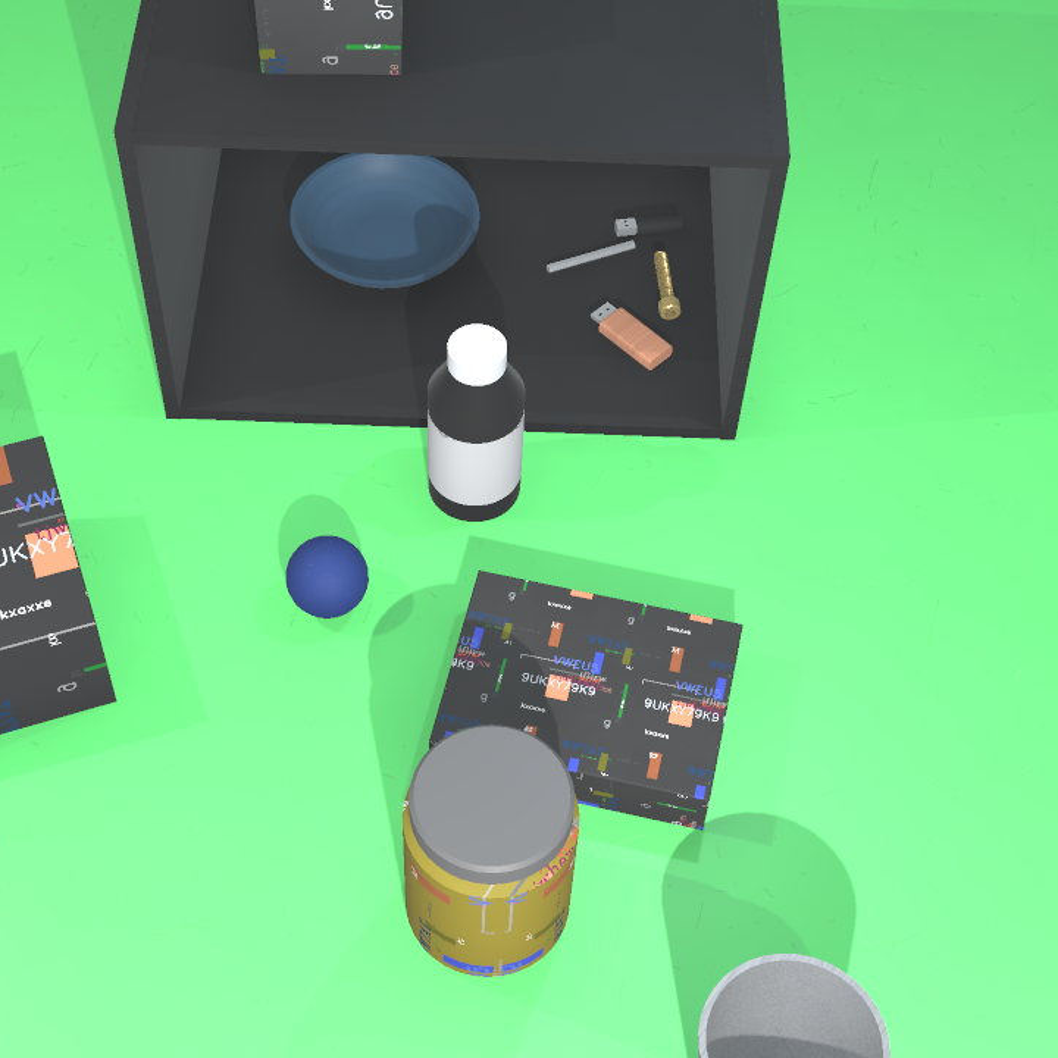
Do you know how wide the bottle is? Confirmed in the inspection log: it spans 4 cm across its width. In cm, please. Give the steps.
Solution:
Actual size ~ 4.0 cm (your figure)
Answer: 4.0 cm
